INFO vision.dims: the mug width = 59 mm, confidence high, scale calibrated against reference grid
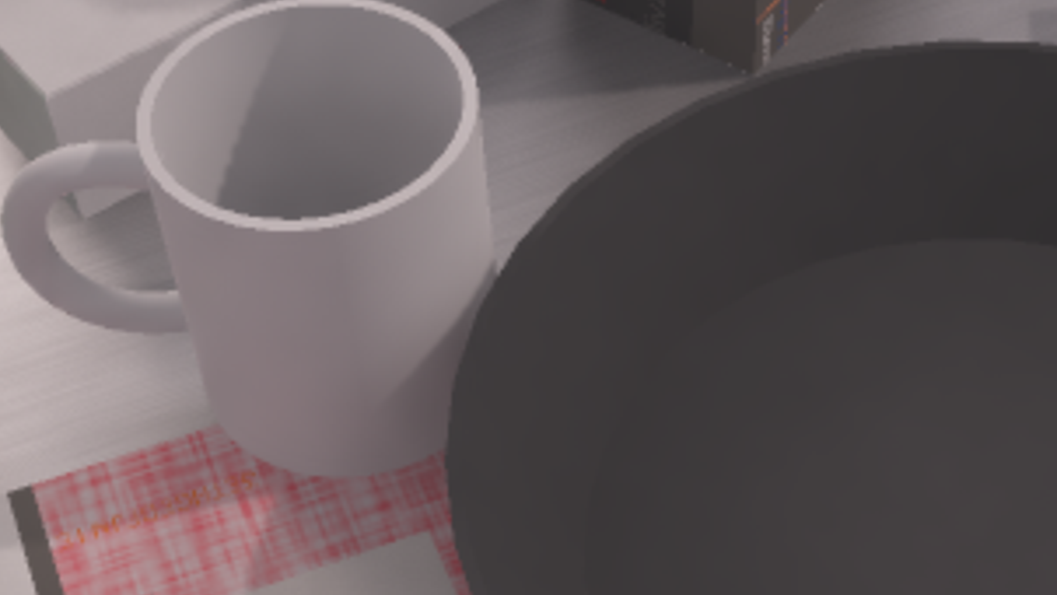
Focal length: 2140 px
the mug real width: 59 mm.
